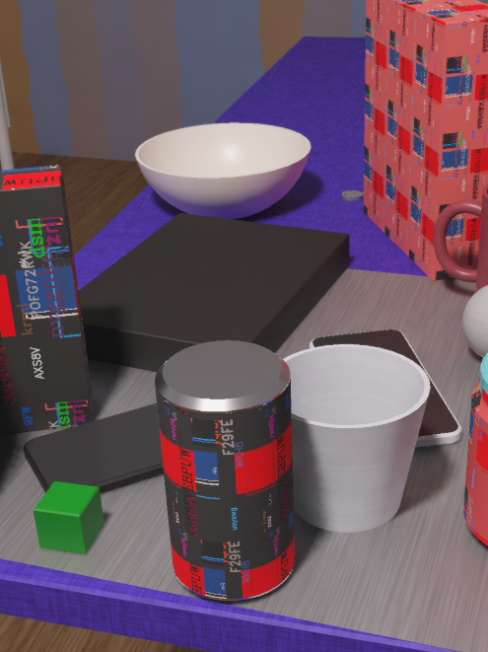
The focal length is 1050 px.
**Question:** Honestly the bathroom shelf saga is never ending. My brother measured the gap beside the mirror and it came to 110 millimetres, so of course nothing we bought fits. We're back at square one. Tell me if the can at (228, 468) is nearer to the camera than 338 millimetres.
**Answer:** nope

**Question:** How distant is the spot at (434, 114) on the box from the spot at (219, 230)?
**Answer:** 208 millimetres

